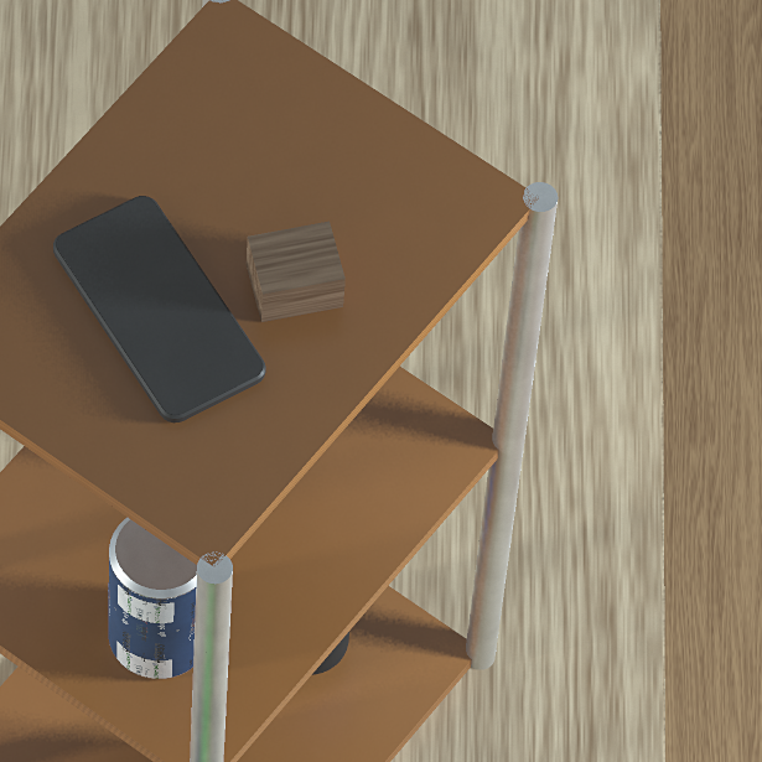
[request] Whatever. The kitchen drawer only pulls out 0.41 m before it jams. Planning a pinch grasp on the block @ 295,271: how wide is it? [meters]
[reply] About 0.06 m.
